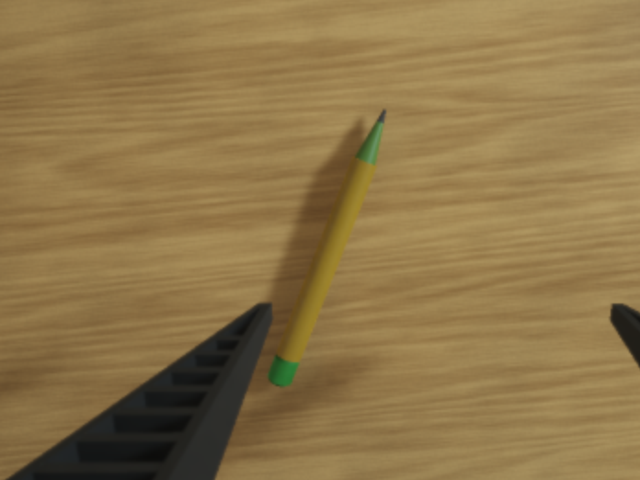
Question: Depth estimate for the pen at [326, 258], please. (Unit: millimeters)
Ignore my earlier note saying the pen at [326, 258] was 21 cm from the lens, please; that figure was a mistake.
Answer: 169

